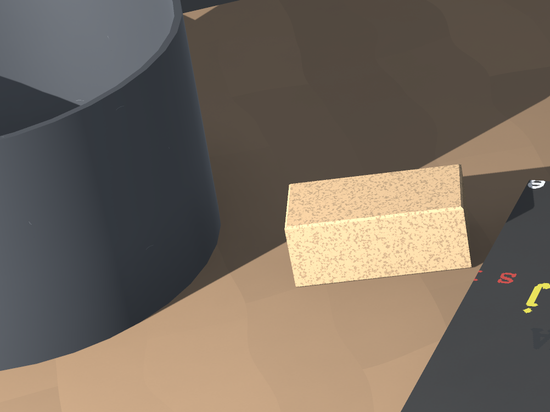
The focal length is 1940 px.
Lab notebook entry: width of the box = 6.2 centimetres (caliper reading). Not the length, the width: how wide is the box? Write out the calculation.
Actual span ≈ 6.2 cm (from the question)
There's nothing to calculate: the width is 6.2 cm.
